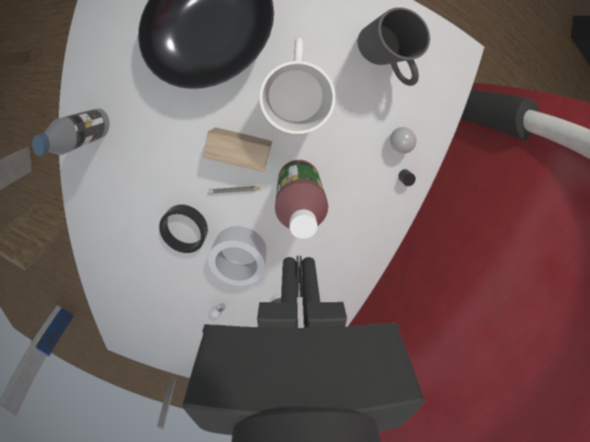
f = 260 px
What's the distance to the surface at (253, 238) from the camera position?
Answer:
Around 43.8 cm.
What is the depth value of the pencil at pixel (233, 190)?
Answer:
Around 41.2 cm.
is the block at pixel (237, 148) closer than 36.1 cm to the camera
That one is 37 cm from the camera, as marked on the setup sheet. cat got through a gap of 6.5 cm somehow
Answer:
Nope.
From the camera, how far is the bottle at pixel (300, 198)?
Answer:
Around 31.7 cm.
